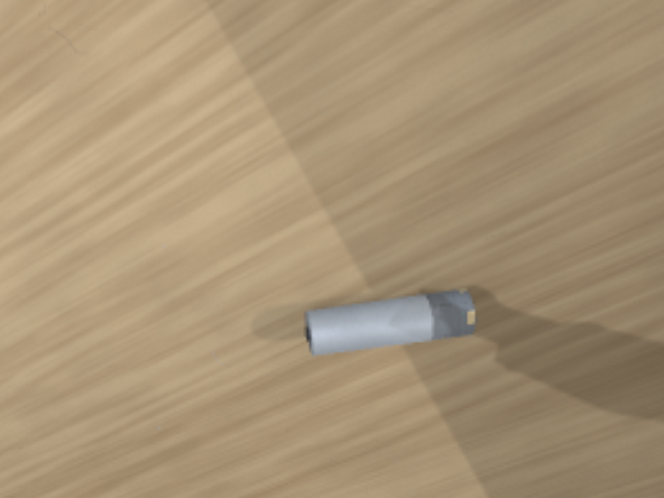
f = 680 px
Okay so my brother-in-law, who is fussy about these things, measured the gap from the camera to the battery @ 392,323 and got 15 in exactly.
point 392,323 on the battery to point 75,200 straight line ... 7.1 in
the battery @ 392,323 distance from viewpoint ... 15 in
